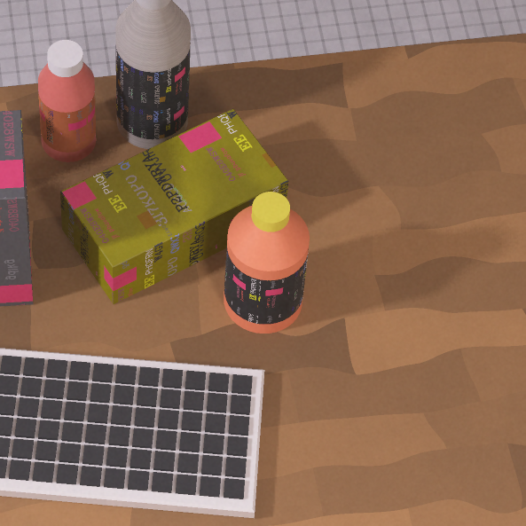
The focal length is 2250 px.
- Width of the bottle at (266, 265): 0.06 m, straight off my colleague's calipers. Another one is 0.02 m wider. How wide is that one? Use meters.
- 0.08 m
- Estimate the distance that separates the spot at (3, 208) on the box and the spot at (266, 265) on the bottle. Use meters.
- 0.2 m
